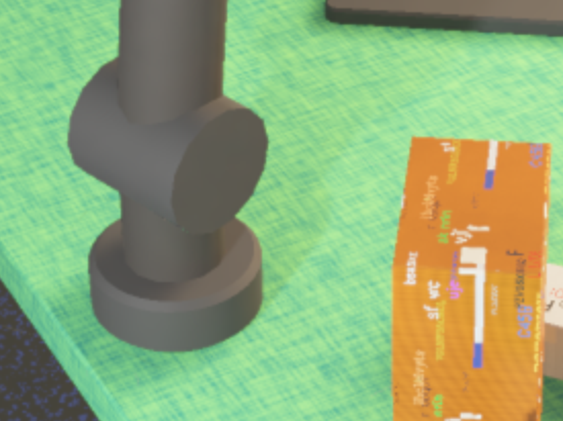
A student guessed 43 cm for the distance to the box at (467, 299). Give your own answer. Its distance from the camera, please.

122 cm

